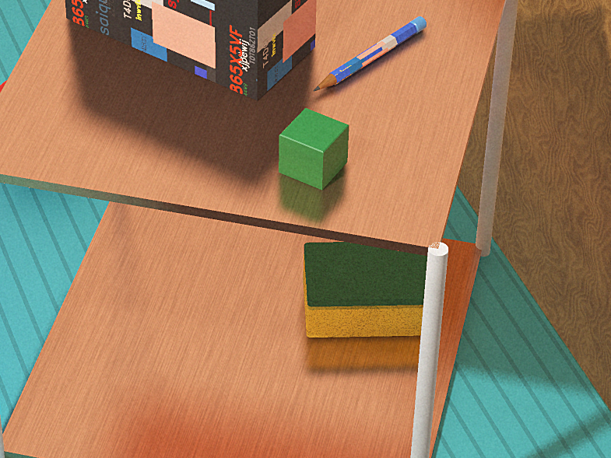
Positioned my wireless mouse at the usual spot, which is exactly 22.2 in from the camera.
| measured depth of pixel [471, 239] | 56 in |
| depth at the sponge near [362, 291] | 52 in |
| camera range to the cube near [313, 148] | 42.4 in |
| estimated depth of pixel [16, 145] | 43.9 in |
